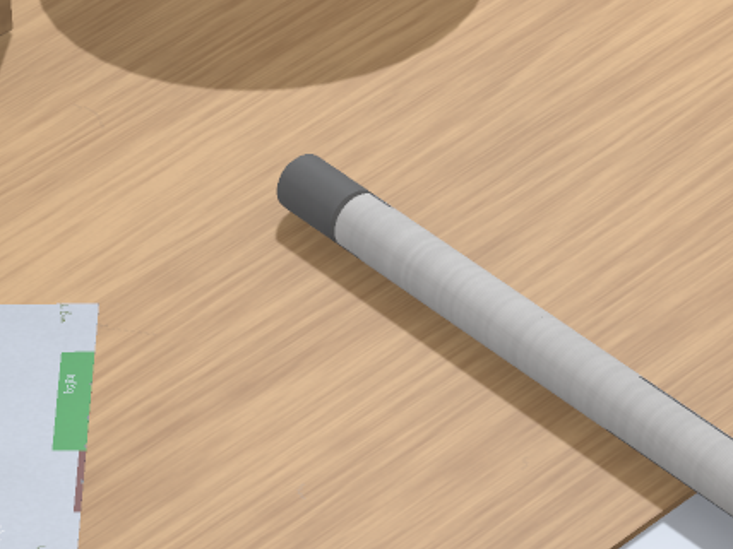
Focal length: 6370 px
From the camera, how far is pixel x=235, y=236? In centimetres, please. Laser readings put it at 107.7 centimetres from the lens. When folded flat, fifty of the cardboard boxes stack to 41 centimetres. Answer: 107.7 centimetres
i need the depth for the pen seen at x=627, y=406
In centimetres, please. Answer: 101.8 centimetres
